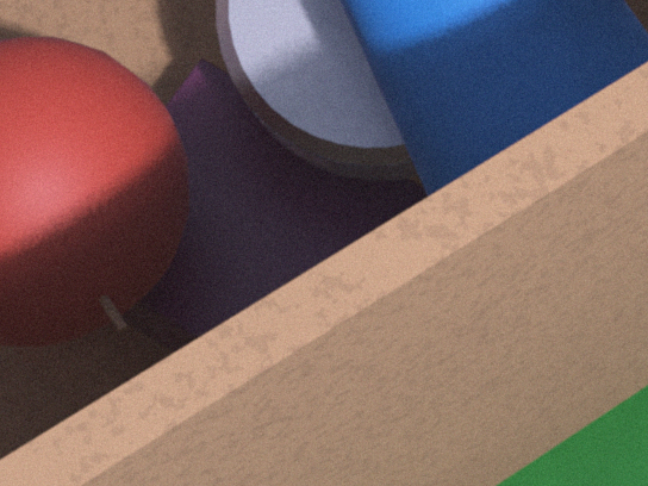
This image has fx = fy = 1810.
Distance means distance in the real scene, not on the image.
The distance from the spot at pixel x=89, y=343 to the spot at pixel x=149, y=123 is 4 inches.
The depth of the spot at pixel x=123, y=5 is 22 inches.
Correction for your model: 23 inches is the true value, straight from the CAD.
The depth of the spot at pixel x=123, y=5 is 23 inches.
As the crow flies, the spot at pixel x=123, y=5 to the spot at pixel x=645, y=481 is 9 inches.
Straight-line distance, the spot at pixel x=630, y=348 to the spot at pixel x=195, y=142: 6 inches.
